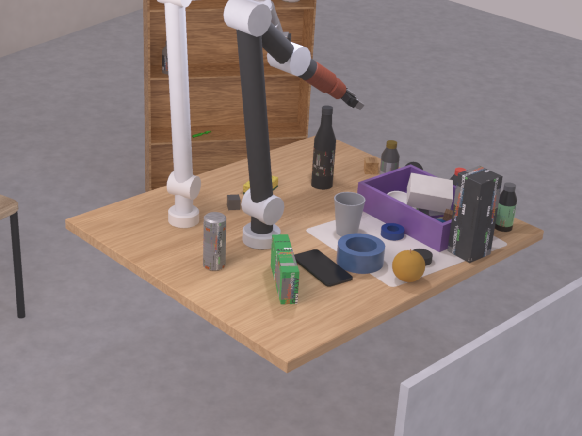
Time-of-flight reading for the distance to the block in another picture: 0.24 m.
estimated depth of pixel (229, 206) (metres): 2.8
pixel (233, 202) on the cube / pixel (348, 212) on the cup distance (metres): 0.3
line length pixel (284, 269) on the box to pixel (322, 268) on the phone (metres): 0.2
